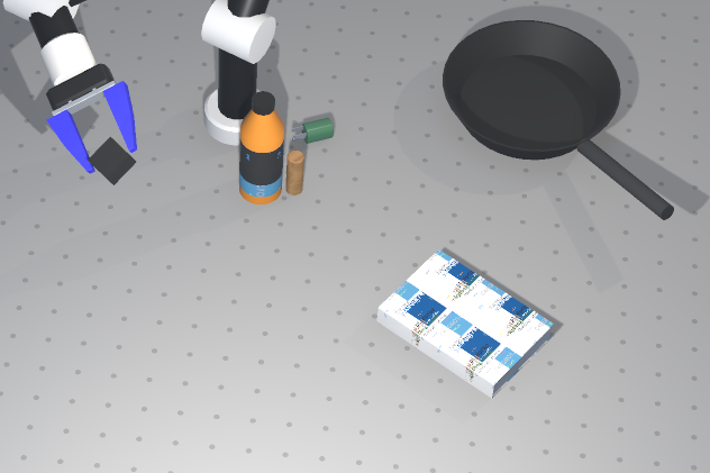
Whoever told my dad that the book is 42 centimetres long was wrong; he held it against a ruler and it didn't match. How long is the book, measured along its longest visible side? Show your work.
Distance from the camera ≈ 318.8 cm
Endpoints: (405, 282), (526, 363)
Apparent size = √((526 − 405)² + (363 − 282)²) = 146 px
Focal length ≈ 2540 px
True size = distance from the camera × apparent size ÷ focal length = 318.8 × 146 ÷ 2540 = 18.3 cm
